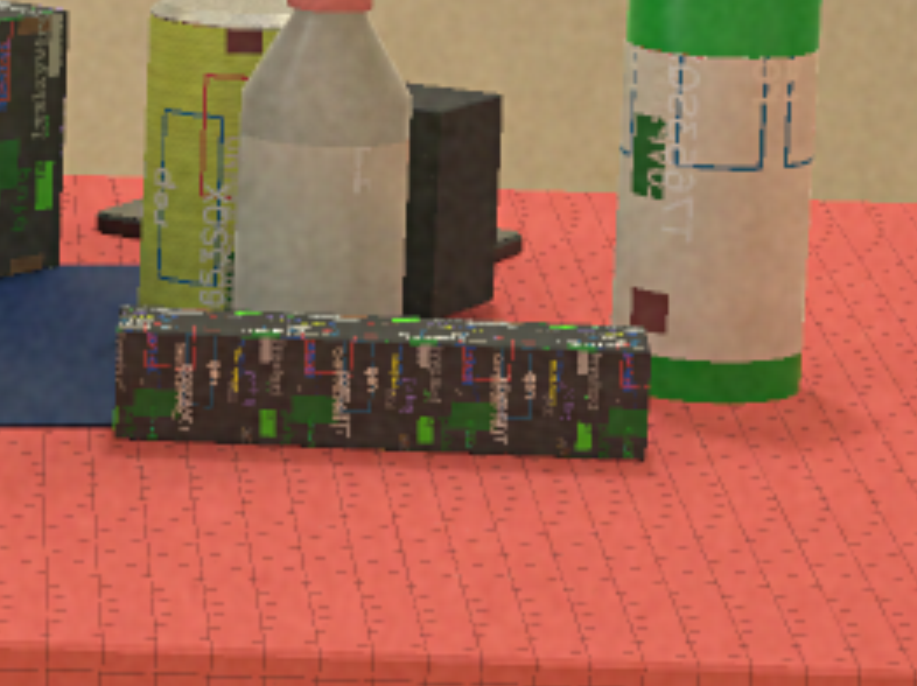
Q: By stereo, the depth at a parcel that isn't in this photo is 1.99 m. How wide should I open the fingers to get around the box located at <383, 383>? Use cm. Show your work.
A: Depth ≈ 240.5 cm
Edges: (379, 450), (385, 317)
Apparent span = √((385 - 379)² + (450 - 317)²) = 133 px
Focal length ≈ 7150 px
Real span = depth × apparent span / focal length = 240.5 × 133 / 7150 = 4.5 cm
